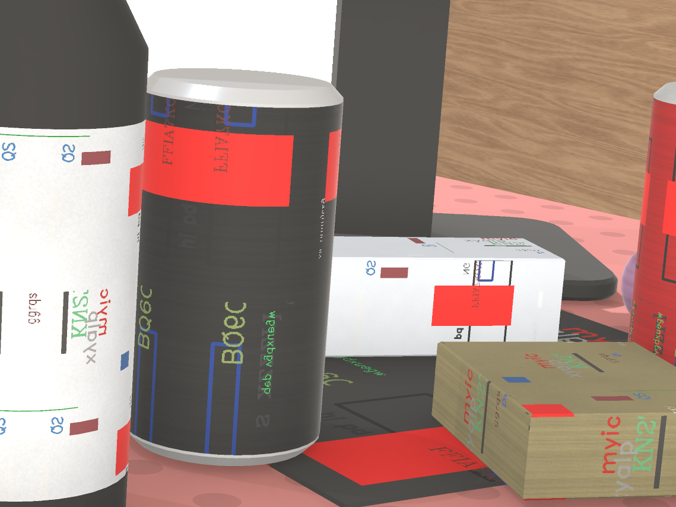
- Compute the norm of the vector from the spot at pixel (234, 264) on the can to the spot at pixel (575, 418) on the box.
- Around 4.6 in.
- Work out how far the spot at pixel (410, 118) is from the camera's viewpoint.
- Around 36.7 in.
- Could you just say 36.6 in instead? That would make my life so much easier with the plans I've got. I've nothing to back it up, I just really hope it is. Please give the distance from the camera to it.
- Around 36.7 in.
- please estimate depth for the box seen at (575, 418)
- Around 22.5 in.
